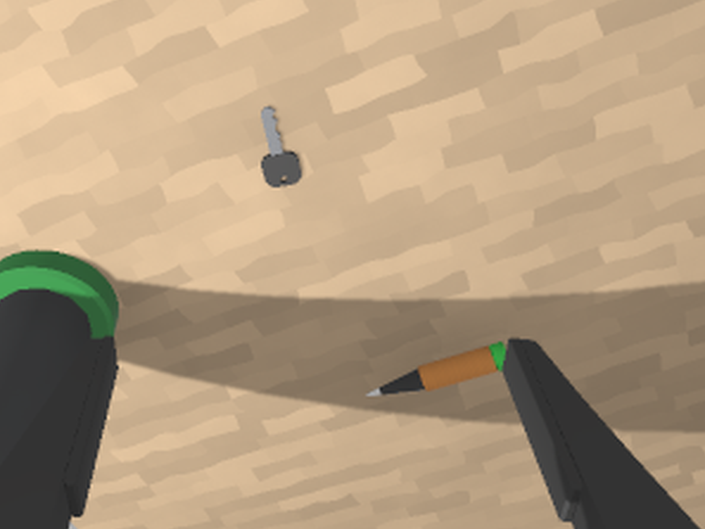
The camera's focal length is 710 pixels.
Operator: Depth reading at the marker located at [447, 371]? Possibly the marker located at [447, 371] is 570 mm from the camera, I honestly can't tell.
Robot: 498 mm.
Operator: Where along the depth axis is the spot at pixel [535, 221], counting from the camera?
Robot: 444 mm.
